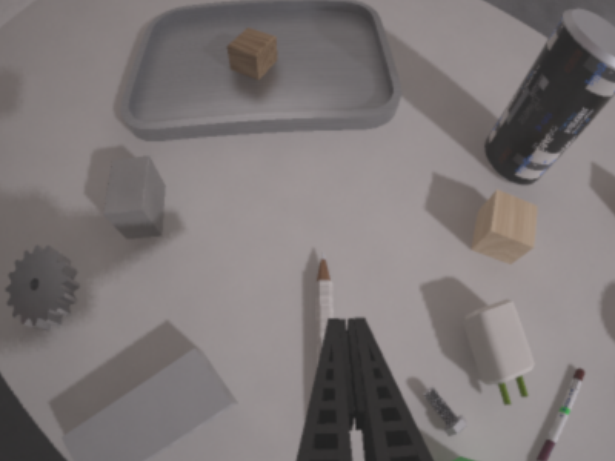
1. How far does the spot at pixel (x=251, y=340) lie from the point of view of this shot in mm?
215 millimeters
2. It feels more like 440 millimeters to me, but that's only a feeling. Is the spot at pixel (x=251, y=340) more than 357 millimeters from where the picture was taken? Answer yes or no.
no
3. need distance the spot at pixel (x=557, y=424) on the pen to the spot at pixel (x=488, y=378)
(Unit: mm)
65 millimeters
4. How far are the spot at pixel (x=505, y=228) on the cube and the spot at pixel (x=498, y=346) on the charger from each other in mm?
72 millimeters
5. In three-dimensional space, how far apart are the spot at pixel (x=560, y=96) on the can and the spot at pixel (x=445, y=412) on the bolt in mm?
193 millimeters
